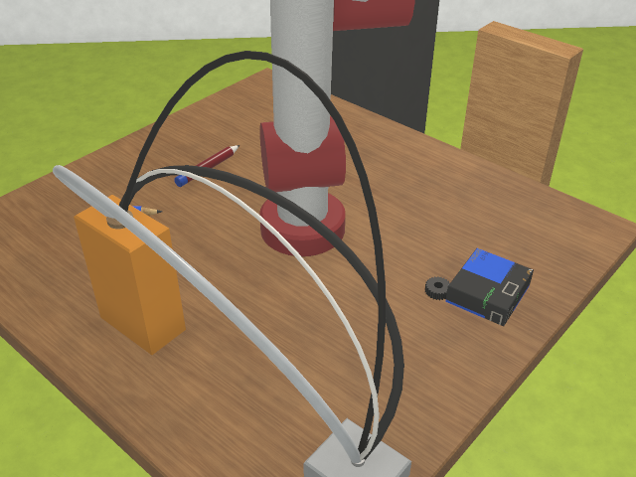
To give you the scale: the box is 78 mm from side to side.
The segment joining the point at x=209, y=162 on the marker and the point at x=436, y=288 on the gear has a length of 406 mm.
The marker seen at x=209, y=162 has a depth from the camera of 1074 mm.
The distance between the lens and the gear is 871 mm.
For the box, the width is 78 mm.
